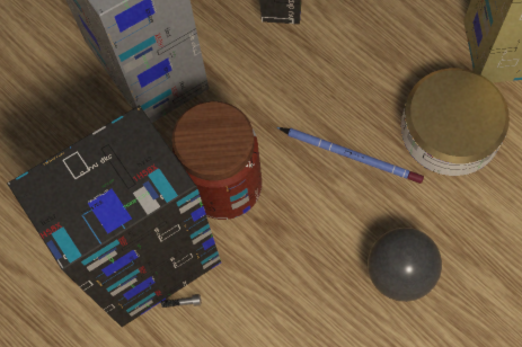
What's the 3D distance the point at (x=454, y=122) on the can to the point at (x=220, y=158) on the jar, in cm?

19.9 cm

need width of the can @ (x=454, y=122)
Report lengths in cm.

8.3 cm

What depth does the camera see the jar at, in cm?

56.4 cm

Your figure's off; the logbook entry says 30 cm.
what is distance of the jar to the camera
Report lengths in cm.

30 cm

